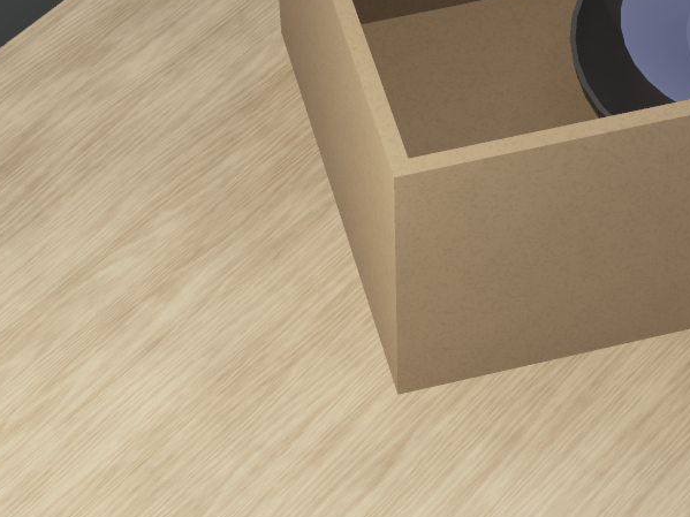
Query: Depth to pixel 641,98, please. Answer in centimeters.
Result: 119.9cm
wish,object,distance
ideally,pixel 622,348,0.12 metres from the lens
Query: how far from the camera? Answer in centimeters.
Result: 110.9cm
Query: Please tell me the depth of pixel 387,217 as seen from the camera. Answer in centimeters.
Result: 100.4cm
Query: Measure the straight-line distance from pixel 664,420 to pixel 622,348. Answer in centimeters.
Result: 4.7cm
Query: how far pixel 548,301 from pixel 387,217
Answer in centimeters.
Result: 10.8cm
